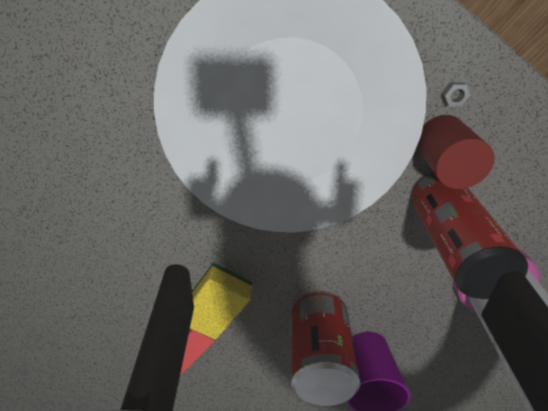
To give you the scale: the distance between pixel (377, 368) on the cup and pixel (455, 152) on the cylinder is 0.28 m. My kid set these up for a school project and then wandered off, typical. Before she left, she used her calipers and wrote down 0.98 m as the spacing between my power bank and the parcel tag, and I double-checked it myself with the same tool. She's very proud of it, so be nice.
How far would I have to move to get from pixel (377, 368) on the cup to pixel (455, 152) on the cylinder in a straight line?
You said it's 0.28 m.

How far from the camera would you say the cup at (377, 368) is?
The depth is 0.46 m.

